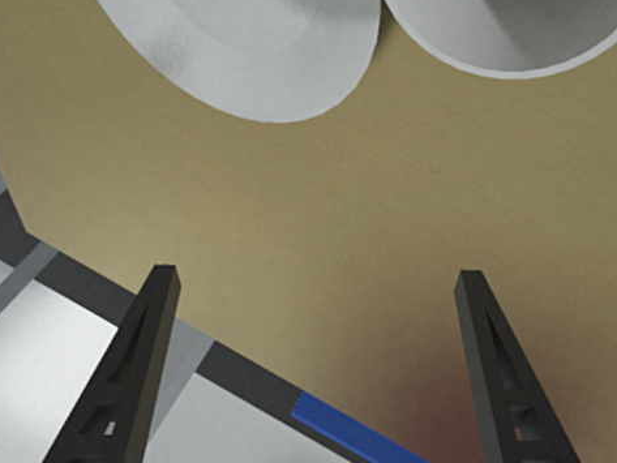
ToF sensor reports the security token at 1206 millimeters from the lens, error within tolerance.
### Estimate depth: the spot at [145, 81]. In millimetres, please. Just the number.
467

